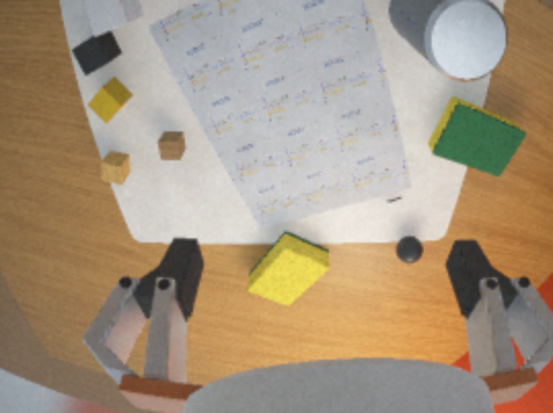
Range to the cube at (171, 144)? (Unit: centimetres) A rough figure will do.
38 cm.
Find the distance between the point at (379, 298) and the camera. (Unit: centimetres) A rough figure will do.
59 cm.
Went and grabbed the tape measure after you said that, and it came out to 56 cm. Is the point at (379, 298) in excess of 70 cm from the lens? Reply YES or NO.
NO.
